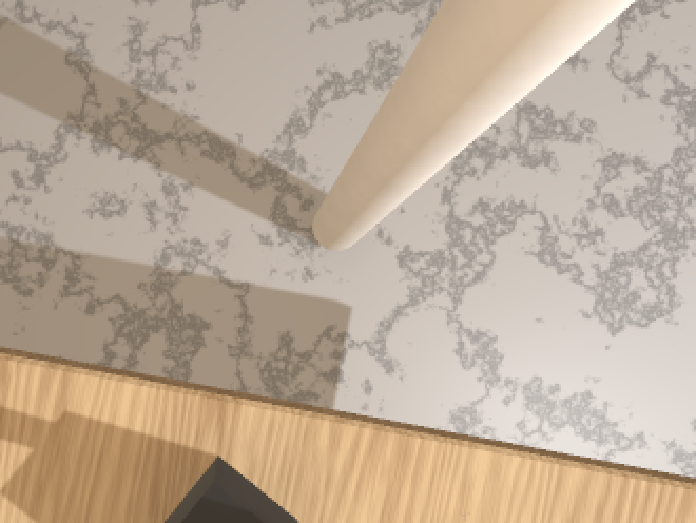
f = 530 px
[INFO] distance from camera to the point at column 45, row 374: 166 millimetres
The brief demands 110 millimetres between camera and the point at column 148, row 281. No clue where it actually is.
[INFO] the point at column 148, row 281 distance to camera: 919 millimetres
